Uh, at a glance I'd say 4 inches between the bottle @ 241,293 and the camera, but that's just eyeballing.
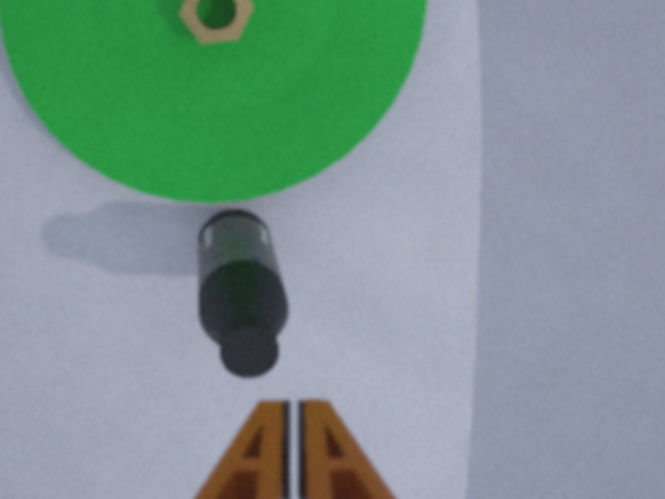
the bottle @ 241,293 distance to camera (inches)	14
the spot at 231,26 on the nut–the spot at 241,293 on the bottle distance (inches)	6
